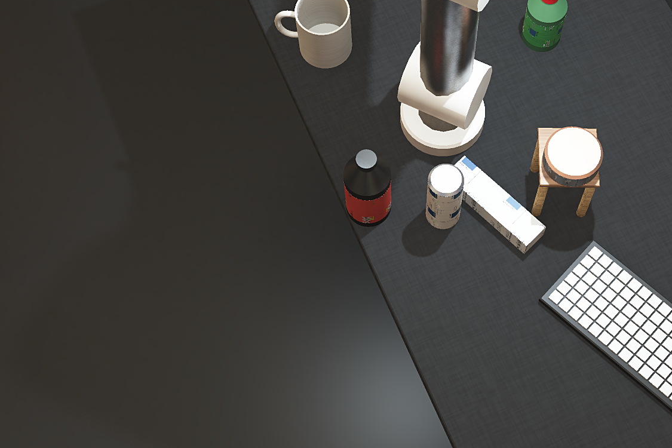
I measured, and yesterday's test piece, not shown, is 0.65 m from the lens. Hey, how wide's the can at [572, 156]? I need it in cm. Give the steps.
Distance: about 165.0 cm
Edges: (545, 145), (599, 167)
Size in pixels = sqrt((599 - 545)^2 + (167 - 145)^2) = 58 px
Focal length: about 1140 px
Real size = distance * size in pixels / focal length = 165.0 * 58 / 1140 = 8.4 cm
